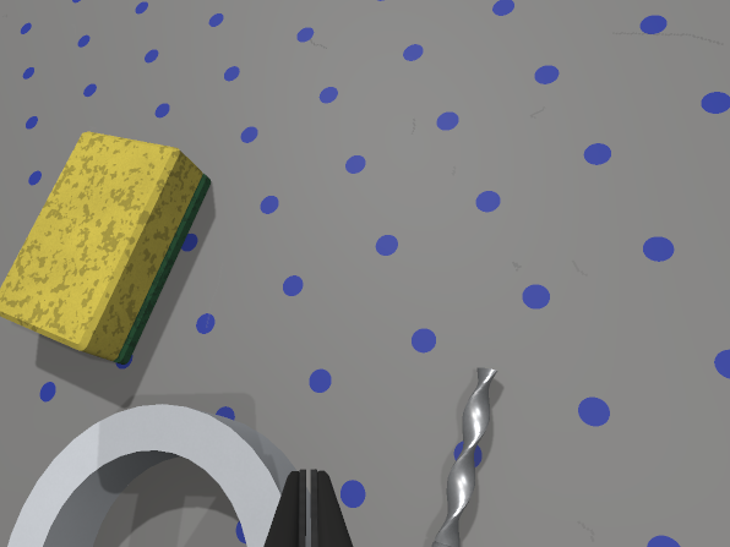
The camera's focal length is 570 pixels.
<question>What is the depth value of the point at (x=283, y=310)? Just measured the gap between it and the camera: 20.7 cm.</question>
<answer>It's 20.7 cm, as stated.</answer>
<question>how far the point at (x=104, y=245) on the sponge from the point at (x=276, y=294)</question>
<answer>I get 6.8 cm.</answer>
